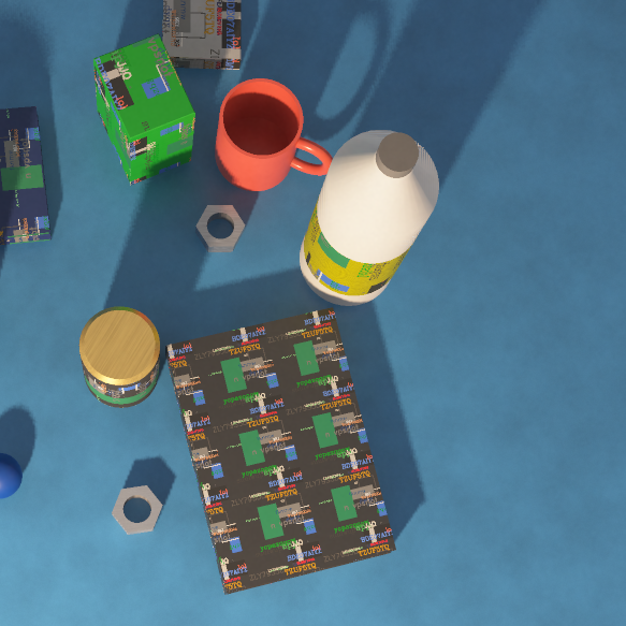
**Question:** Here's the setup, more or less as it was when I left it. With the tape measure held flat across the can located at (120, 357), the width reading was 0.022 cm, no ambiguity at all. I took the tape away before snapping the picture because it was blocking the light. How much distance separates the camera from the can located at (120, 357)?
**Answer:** 135 cm.

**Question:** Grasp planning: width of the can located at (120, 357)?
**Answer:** Roughly 6 cm. The 0.022 cm figure must have the wrong number or unit.

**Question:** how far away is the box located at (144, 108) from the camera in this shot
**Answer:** 138 cm.

